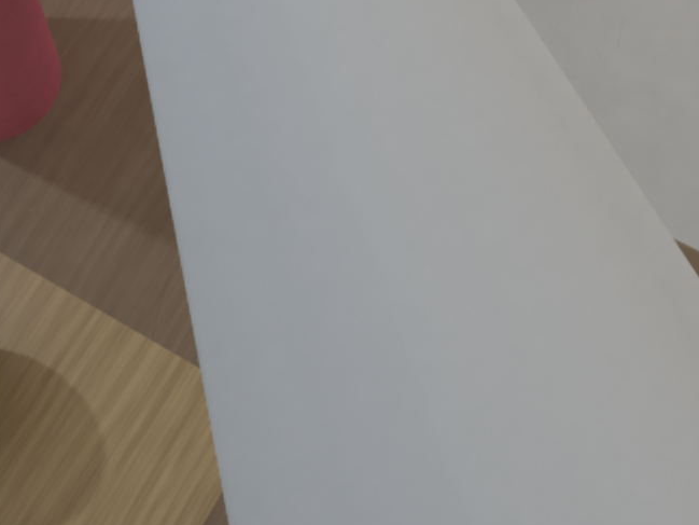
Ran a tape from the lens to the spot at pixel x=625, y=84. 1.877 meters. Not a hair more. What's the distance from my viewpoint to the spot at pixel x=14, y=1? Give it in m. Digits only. 0.544
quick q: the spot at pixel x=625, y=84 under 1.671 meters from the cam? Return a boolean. False
